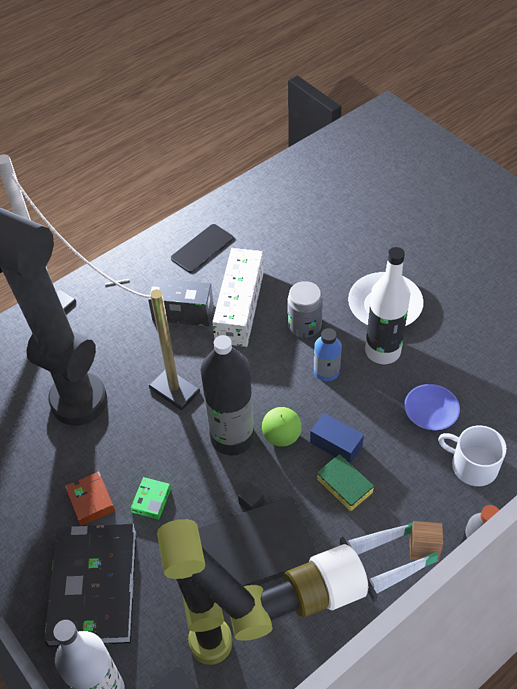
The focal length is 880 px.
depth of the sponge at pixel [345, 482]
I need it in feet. 5 ft
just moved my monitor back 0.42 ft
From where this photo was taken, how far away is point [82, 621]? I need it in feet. 5 ft
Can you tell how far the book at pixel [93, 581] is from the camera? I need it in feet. 5 ft
